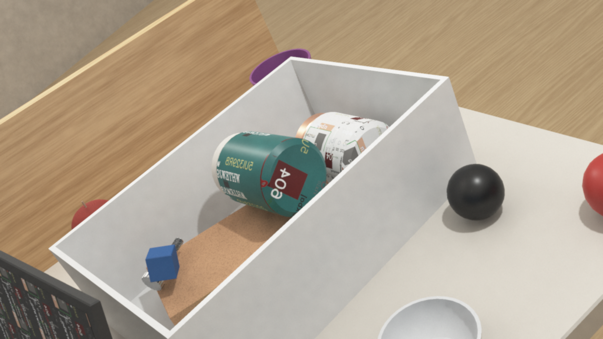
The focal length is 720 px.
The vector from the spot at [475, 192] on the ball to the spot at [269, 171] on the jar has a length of 20.2 cm.
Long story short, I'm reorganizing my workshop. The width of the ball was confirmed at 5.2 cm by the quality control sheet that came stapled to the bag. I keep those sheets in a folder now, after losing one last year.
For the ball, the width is 5.2 cm.
